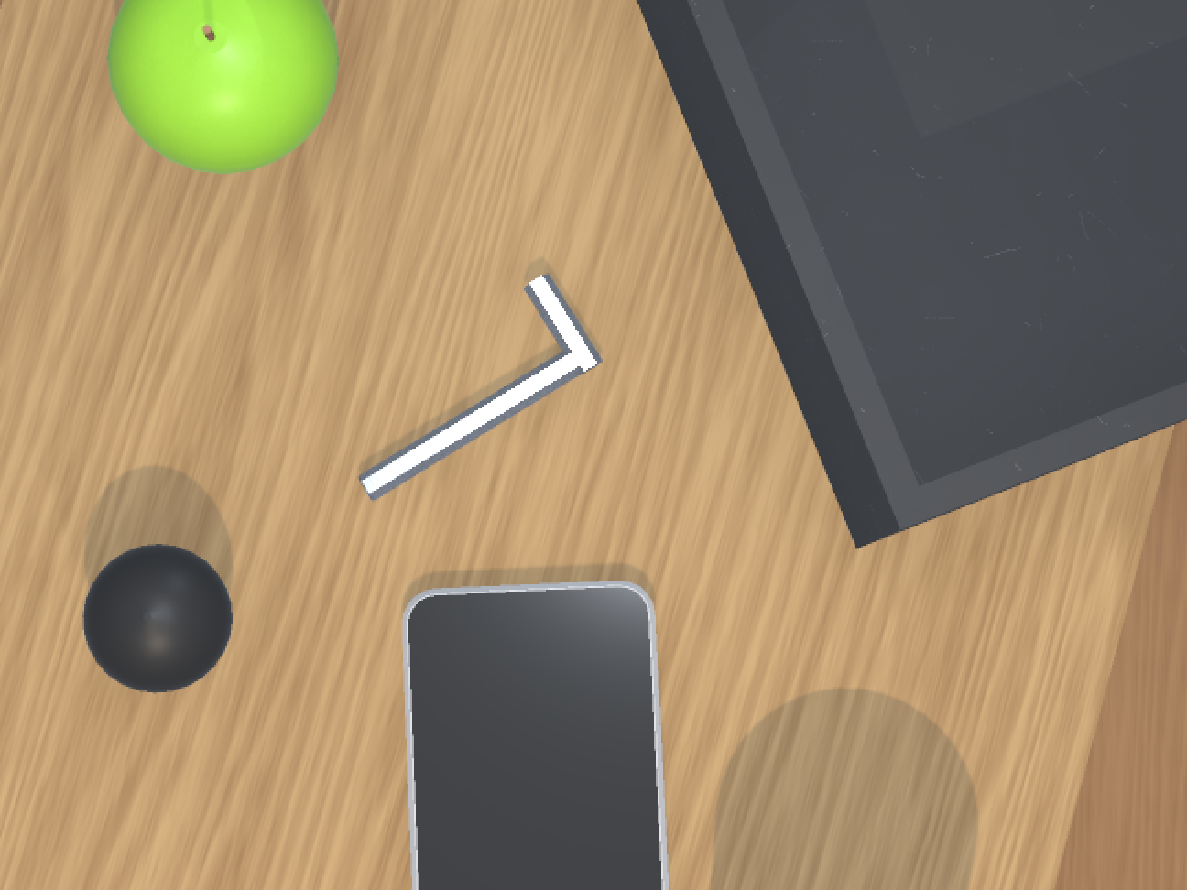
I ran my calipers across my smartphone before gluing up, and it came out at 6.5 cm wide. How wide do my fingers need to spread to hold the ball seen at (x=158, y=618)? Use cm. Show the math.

Distance ≈ 85.0 cm
Opposite edges: (83, 618), (231, 618)
Apparent span = 231 − 83 = 148 px
Focal length ≈ 2980 px
True span = distance × apparent span ÷ focal length = 85.0 × 148 ÷ 2980 = 4.2 cm
